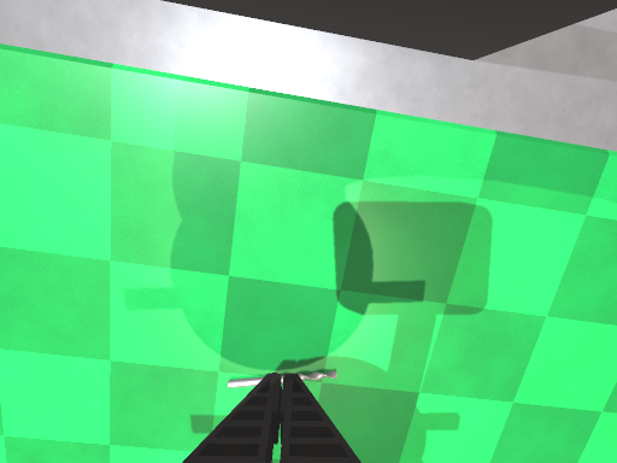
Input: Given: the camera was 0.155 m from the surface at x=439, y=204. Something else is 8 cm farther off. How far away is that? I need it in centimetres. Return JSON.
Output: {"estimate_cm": 23.5}
